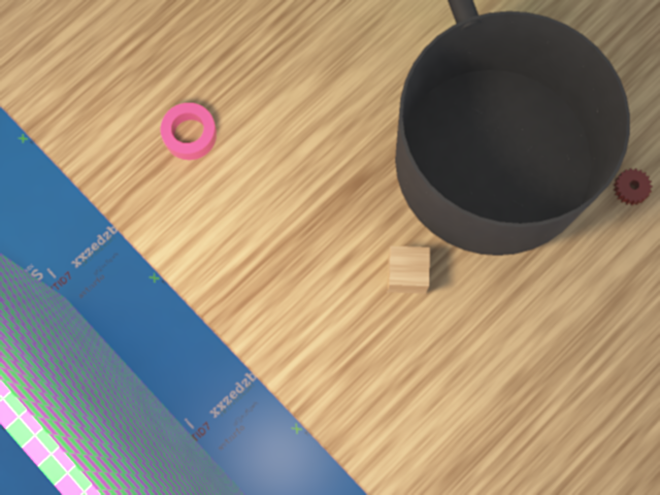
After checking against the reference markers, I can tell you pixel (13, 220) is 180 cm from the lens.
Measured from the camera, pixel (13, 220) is 180 cm away.
